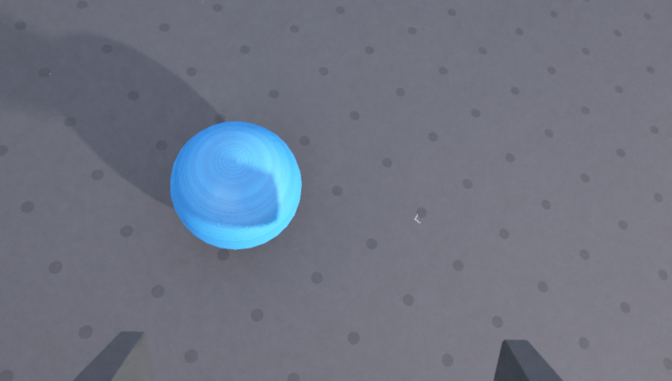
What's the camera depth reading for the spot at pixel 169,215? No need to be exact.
21 centimetres
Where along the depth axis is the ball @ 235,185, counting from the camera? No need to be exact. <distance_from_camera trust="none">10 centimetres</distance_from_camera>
16 centimetres
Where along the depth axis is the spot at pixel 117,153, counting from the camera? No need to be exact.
21 centimetres
